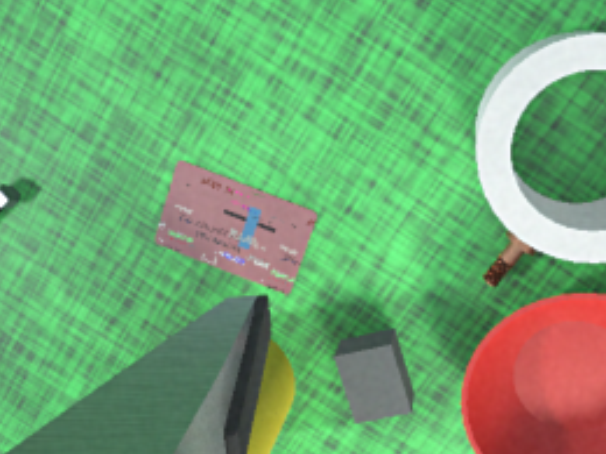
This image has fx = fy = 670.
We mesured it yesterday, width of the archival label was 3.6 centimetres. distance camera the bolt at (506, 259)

I'd say 35 centimetres.

